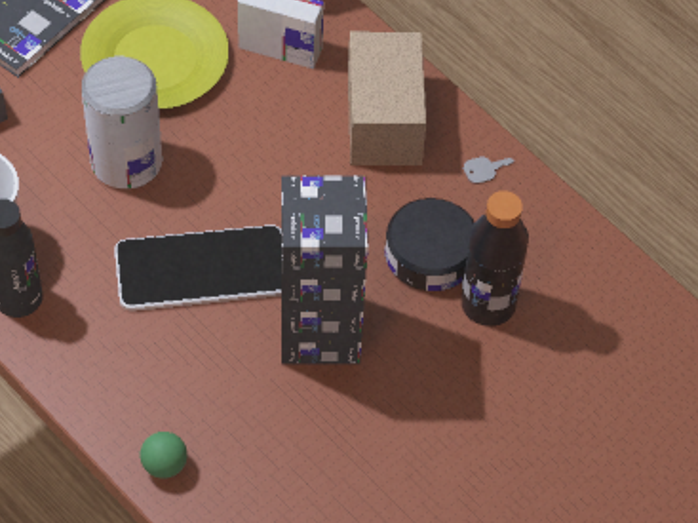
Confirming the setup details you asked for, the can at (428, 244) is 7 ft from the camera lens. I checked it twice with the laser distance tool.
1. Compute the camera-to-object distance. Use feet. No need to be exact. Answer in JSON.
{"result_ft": 7}
